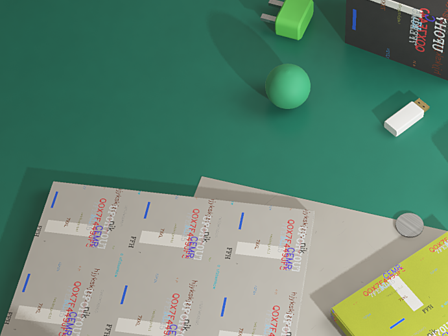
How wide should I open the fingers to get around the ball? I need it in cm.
4.2 cm
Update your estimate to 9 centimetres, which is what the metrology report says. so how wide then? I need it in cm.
9 cm
